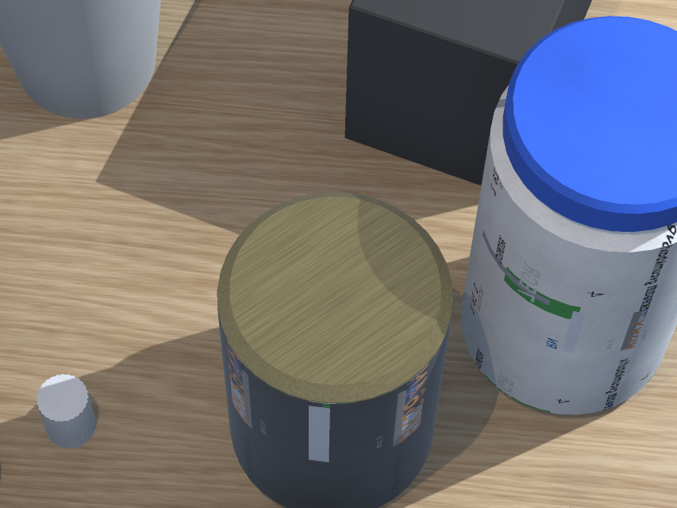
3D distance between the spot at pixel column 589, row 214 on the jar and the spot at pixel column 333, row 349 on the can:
8.8 centimeters
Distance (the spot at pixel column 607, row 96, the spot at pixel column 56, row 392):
22.3 centimeters
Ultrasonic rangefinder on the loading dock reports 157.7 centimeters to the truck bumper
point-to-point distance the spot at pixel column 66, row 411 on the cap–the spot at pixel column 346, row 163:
15.6 centimeters
